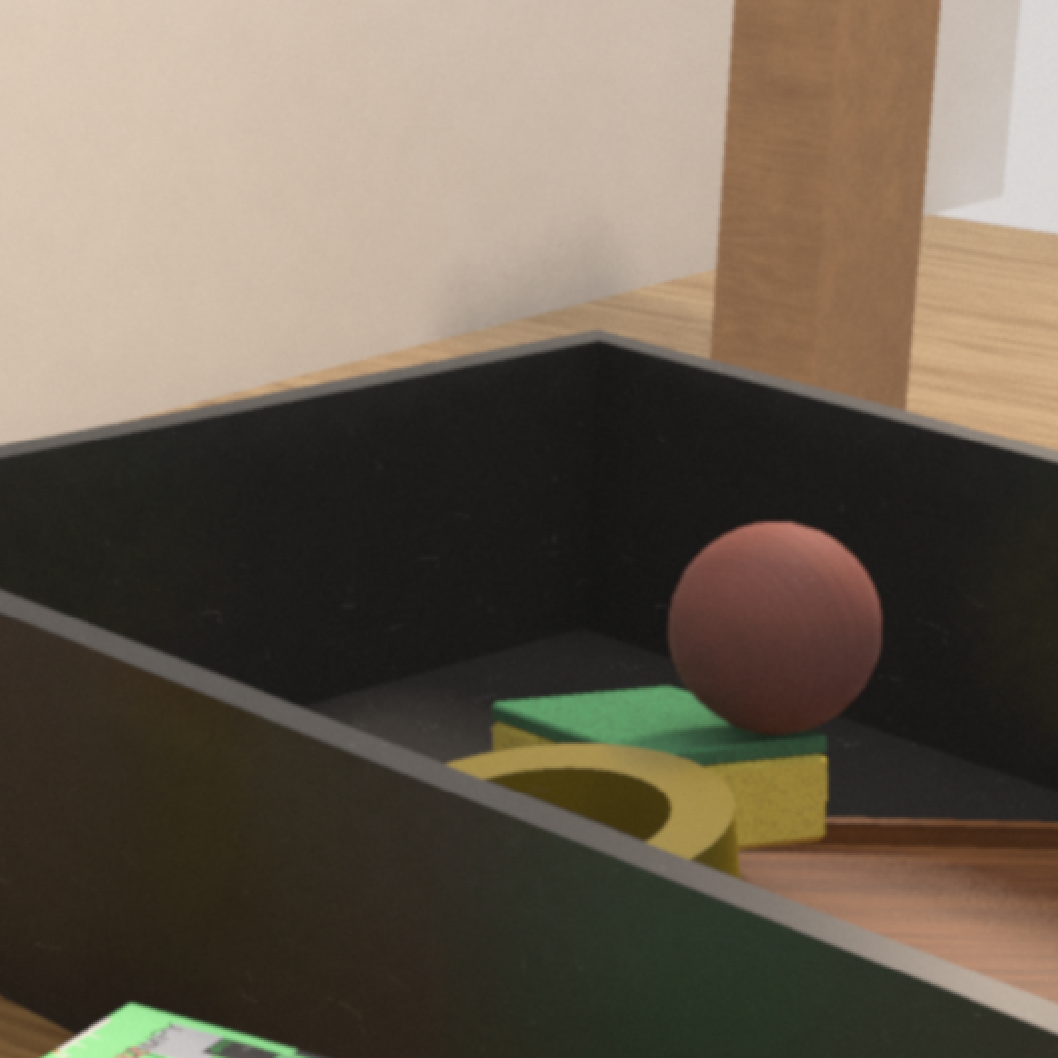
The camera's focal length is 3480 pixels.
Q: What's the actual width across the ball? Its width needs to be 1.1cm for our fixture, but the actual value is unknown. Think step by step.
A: Depth ≈ 107.9 cm
Edges: (671, 628), (880, 628)
Size in the image = 880 − 671 = 209 px
True size = depth × size in the image ÷ focal length = 107.9 × 209 ÷ 3480 = 6.5 cm
